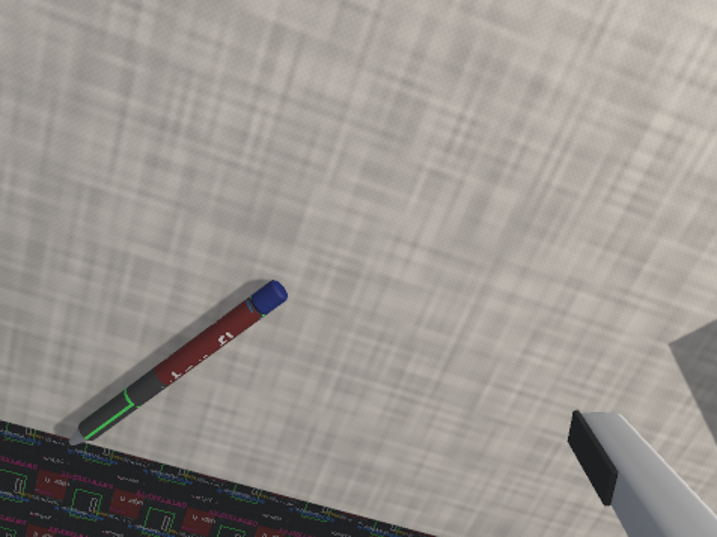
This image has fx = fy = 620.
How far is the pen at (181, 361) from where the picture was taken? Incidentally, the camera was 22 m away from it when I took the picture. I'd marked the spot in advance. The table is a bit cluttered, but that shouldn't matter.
It looks closer to 21.9 centimeters, so I'd double-check that 22 m.
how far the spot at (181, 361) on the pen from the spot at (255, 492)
127.8 centimeters
